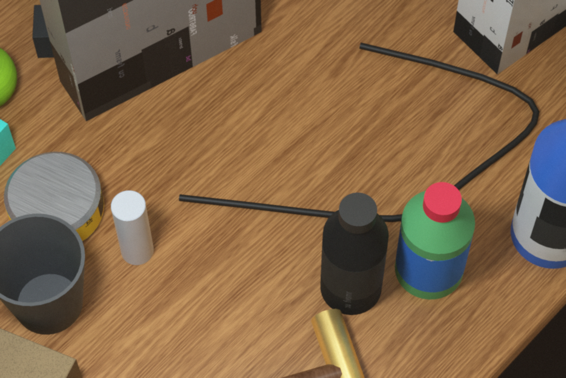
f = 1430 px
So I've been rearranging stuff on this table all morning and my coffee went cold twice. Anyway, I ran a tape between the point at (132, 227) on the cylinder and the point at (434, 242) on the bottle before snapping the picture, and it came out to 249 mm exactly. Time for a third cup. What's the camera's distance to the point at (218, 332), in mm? ~1219 mm.
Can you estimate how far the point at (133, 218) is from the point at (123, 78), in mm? ~176 mm.
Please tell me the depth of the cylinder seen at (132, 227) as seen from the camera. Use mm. ~1187 mm.
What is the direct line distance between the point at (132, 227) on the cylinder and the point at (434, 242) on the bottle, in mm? 249 mm.
